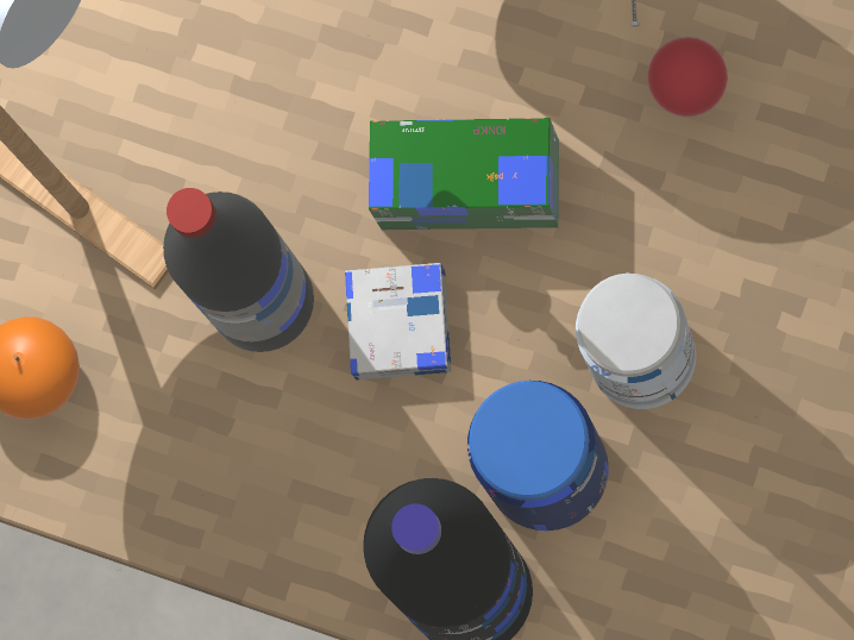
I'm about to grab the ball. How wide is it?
0.06 m
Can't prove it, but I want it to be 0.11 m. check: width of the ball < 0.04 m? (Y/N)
N
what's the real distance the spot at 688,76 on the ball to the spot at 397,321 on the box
0.27 m
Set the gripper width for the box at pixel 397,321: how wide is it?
0.07 m
